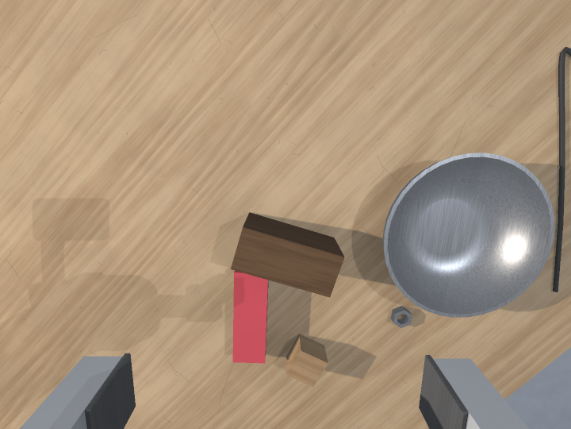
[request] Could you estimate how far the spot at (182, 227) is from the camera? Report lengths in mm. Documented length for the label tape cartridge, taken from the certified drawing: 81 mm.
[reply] Approximately 305 mm
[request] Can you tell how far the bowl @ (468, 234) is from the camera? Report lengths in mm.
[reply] Approximately 305 mm
